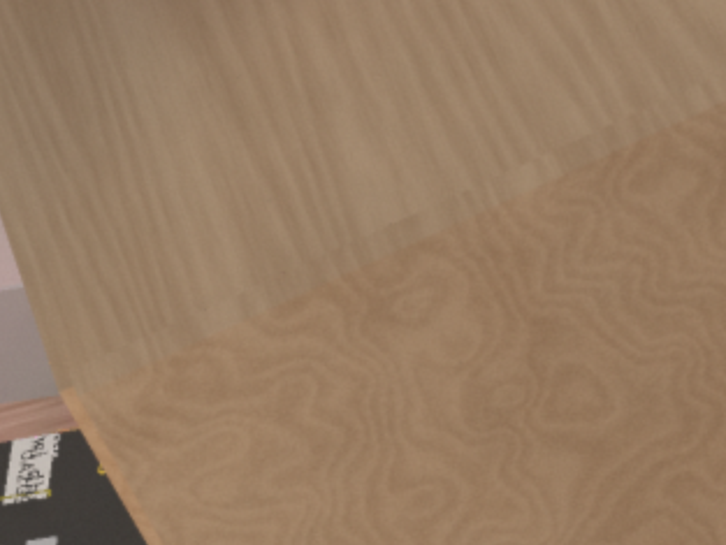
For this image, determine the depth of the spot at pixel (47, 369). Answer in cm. About 168.4 centimeters
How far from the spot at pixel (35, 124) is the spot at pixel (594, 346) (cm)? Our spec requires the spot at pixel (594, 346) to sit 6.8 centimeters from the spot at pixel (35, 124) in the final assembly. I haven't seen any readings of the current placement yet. About 13.3 centimeters
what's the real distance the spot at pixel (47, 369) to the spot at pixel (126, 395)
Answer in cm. About 75.1 centimeters
